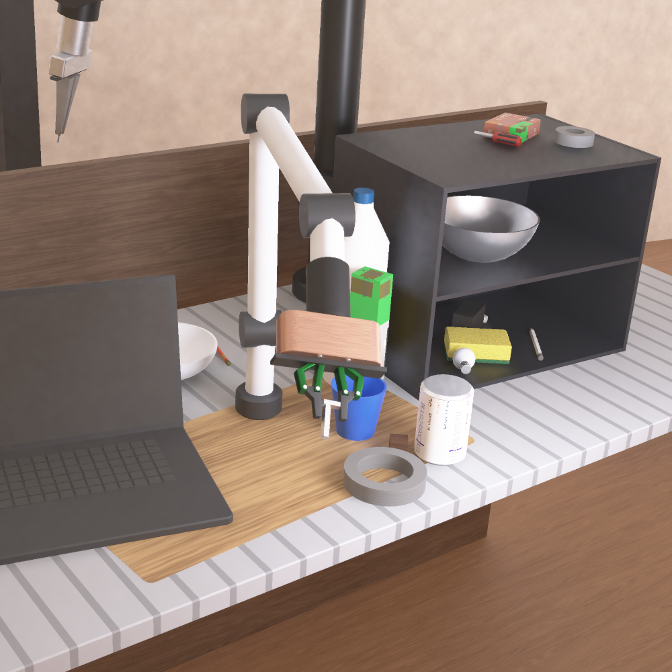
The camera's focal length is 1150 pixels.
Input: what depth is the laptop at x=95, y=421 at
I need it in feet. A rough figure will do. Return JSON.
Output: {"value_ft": 5}
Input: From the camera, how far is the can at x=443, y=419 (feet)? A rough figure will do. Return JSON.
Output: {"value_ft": 5}
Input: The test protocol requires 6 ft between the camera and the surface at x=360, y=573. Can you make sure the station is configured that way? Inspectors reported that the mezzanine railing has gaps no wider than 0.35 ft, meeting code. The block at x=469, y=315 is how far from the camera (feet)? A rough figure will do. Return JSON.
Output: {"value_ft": 6}
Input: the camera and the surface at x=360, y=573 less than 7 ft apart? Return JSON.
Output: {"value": false}
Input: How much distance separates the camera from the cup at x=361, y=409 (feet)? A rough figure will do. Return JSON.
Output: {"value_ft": 5}
